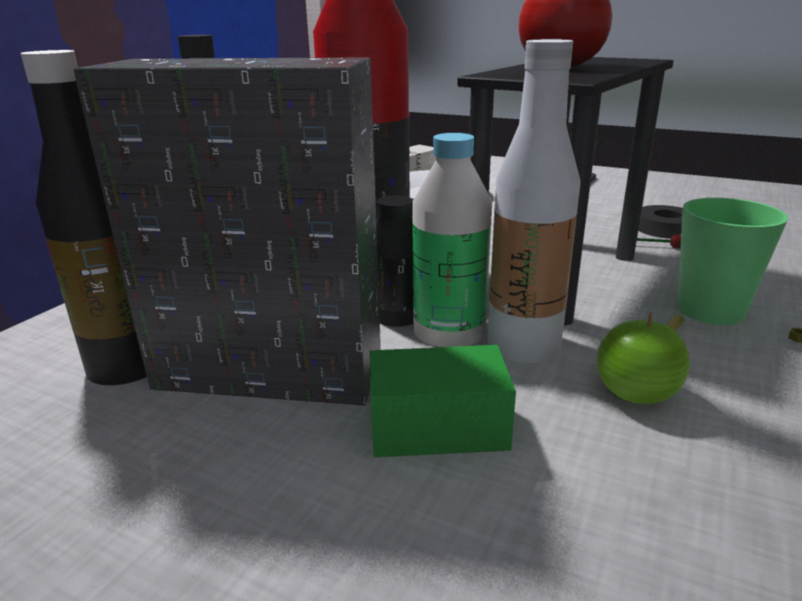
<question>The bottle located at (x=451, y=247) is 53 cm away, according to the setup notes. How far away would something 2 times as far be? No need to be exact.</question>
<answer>106 cm</answer>
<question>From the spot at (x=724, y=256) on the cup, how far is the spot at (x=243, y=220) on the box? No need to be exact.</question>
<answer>44 cm</answer>
